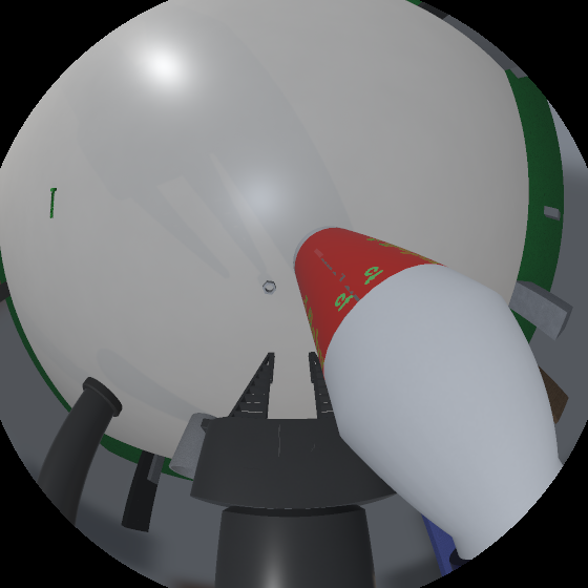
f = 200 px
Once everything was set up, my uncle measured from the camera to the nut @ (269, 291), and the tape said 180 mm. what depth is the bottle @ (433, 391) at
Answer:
25 mm
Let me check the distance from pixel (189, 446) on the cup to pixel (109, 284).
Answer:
235 mm
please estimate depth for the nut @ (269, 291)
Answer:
180 mm
